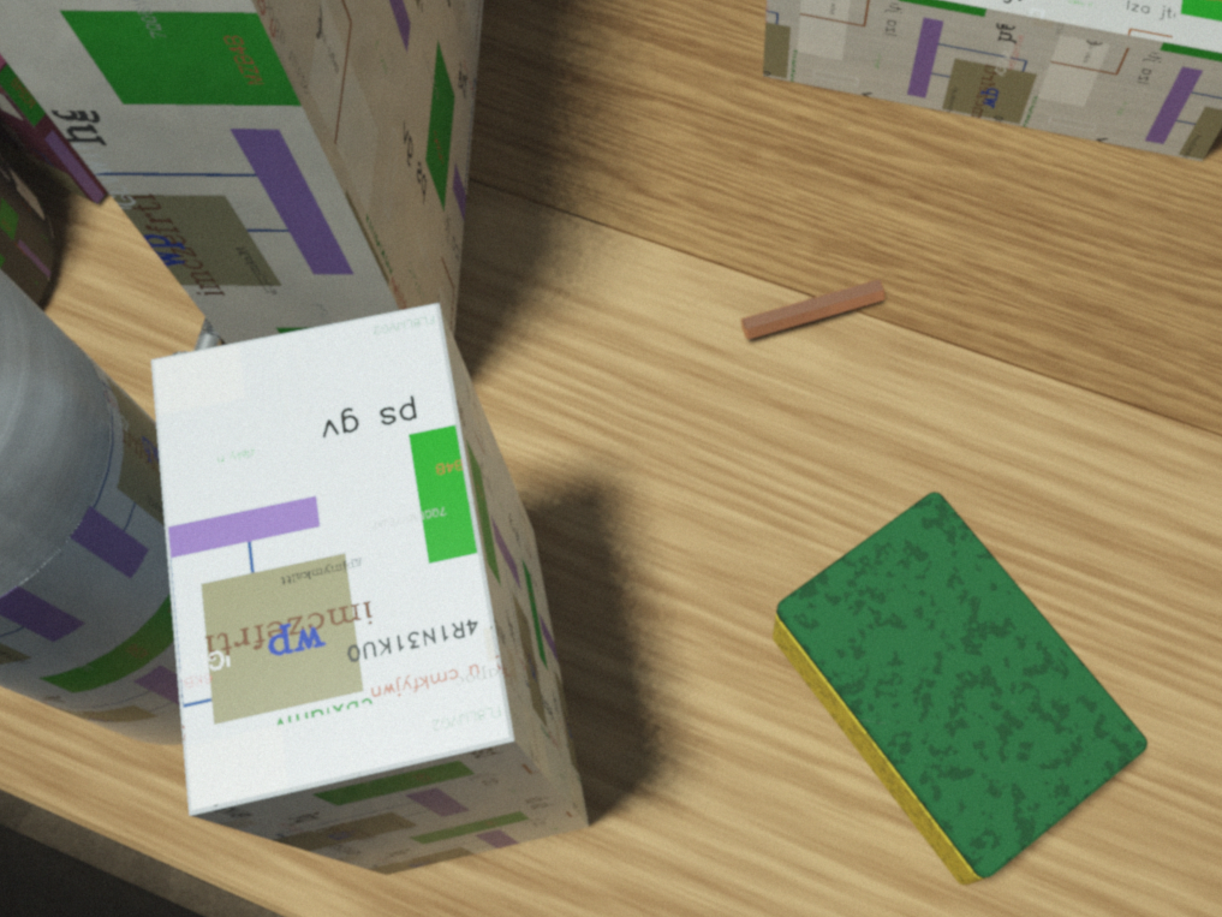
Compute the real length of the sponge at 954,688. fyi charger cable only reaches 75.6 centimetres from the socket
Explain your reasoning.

Distance from the camera: about 38.7 cm
Opposite edges: (843, 555), (1060, 820)
Size in the image = sqrt((1060 - 843)^2 + (820 - 555)^2) = 343 px
Focal length: about 1330 px
Actual size = distance from the camera * size in the image / focal length = 38.7 * 343 / 1330 = 10.0 cm
